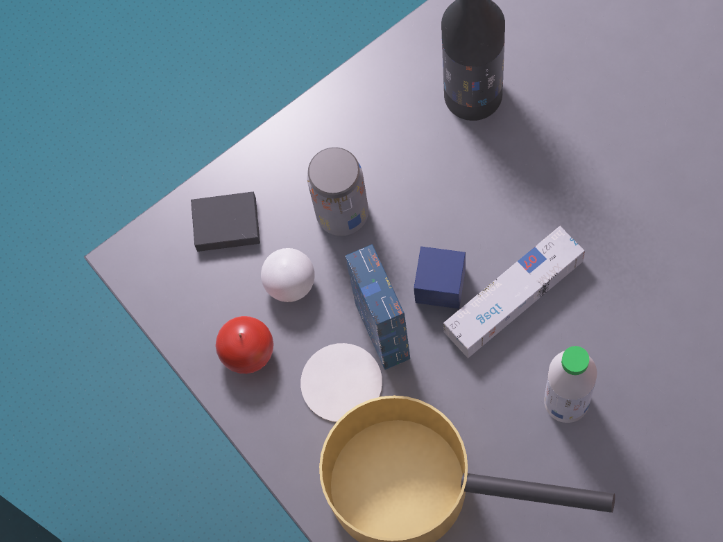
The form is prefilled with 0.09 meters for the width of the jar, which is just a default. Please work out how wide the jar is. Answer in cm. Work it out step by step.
Distance from the camera ≈ 189.9 cm
Edges: (312, 197), (364, 184)
Apparent size = √((364 - 312)² + (197 - 184)²) = 54 px
Focal length ≈ 1580 px
True size = distance from the camera · apparent size / focal length = 189.9 · 54 / 1580 = 6.5 cm
